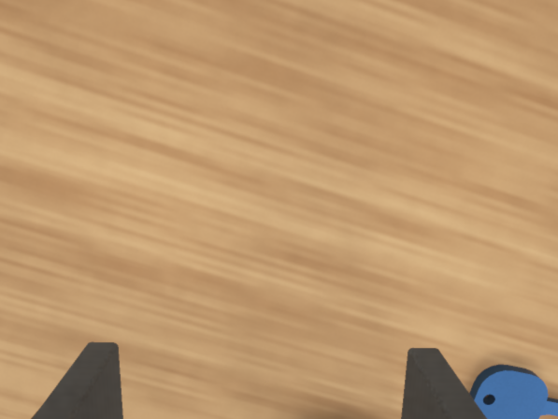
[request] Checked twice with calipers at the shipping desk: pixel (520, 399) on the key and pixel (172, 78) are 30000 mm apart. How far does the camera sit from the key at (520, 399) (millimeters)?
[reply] The key at (520, 399) sits about 147 mm away.
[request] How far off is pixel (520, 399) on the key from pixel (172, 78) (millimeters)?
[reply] About 148 mm, going by the photo. Is 30000 mm a typo?
